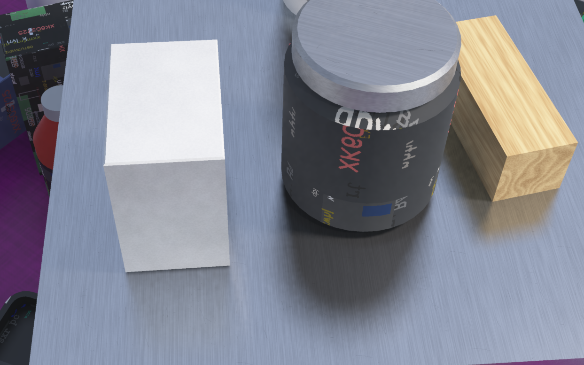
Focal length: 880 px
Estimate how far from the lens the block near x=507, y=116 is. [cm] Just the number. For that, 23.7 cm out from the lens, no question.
23.7

